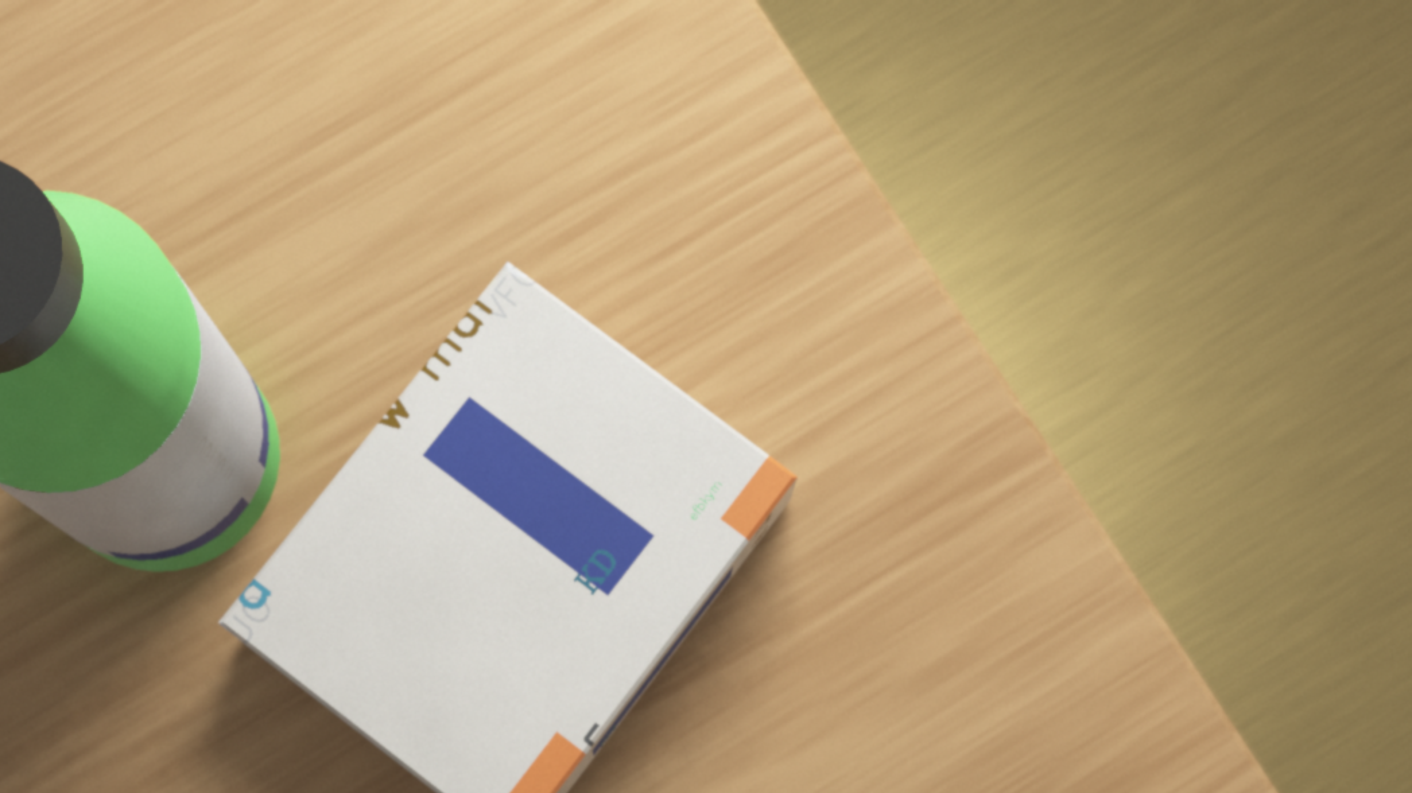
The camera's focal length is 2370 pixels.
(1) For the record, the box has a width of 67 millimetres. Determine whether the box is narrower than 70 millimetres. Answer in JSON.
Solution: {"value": true}
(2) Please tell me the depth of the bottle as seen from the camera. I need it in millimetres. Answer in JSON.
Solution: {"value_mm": 334}
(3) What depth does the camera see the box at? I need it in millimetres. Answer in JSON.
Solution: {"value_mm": 421}
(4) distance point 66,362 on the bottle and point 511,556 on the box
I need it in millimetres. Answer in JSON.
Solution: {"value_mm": 109}
